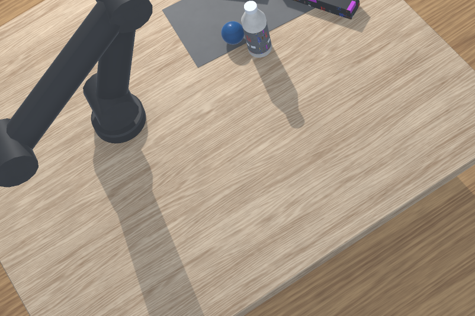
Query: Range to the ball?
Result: 8.8ft
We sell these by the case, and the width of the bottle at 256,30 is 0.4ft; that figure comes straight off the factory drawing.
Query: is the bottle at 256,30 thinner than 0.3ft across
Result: no
